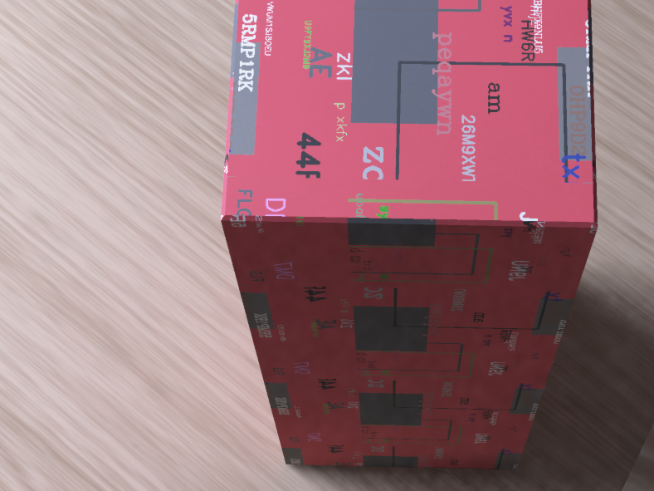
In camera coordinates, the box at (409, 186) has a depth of 28.9cm.
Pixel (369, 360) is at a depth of 36.7cm.
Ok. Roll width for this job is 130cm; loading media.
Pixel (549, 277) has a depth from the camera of 31cm.
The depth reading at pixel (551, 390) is 47.6cm.
